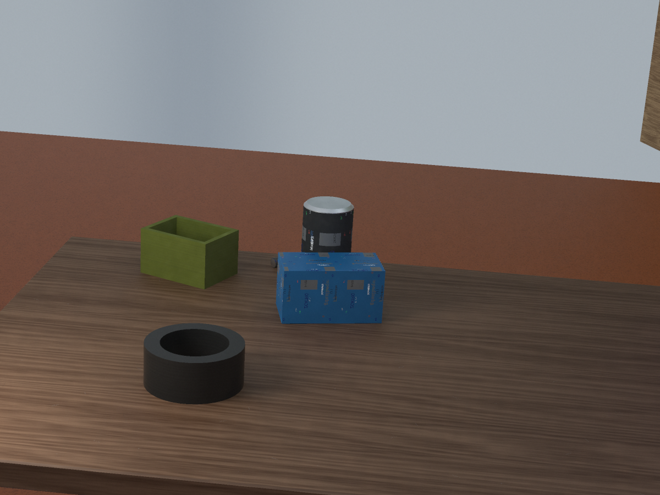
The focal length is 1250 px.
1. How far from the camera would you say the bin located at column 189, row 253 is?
Around 1.65 m.
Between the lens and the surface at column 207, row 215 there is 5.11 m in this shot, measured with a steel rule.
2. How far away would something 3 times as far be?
15.33 m.
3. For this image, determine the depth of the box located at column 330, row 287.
Around 1.55 m.
